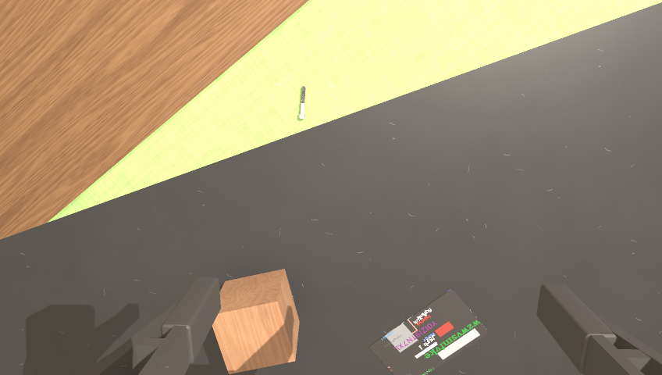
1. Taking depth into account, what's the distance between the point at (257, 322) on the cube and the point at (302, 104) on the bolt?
Straight-line distance, the point at (257, 322) on the cube to the point at (302, 104) on the bolt: 156 millimeters.
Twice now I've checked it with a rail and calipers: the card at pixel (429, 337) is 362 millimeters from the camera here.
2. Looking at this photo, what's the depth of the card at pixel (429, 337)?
The z-distance from the camera to the card at pixel (429, 337) is 362 millimeters.
